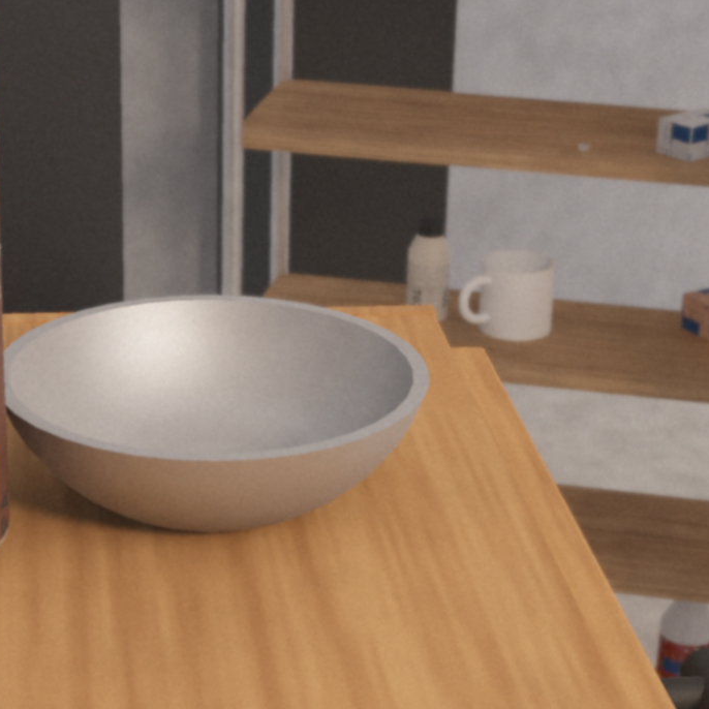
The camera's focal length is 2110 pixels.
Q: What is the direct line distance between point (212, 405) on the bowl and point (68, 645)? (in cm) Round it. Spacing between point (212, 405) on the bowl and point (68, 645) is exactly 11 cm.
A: I'll go with the given 11 cm.
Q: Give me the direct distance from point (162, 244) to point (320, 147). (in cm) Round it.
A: Straight line: 114 cm.
